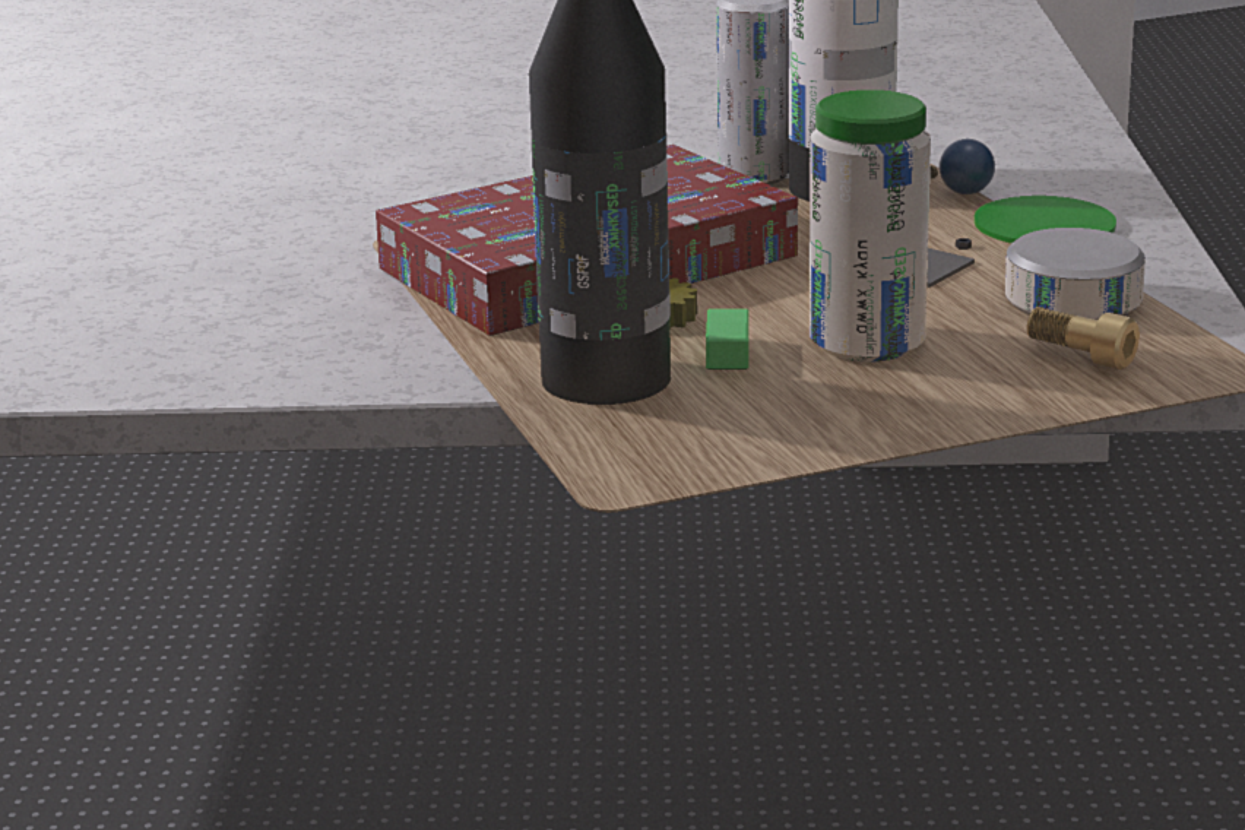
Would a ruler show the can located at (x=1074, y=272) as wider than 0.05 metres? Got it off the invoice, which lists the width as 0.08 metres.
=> Yes.
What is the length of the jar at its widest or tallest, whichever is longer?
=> 0.15 metres end to end.
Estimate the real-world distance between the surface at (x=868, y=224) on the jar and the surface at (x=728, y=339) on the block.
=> I get 0.1 metres.
